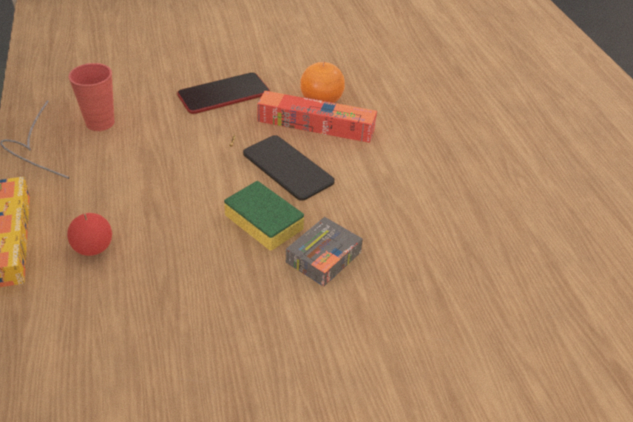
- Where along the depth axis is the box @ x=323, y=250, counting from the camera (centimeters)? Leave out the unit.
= 95.5
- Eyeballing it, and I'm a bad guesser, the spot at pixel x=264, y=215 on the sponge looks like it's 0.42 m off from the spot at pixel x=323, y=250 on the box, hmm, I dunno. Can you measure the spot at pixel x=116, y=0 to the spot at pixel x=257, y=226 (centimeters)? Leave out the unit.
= 81.3
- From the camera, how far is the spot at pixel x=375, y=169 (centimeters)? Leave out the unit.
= 113.4
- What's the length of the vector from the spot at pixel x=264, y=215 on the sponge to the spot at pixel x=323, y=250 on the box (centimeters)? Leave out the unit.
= 10.5
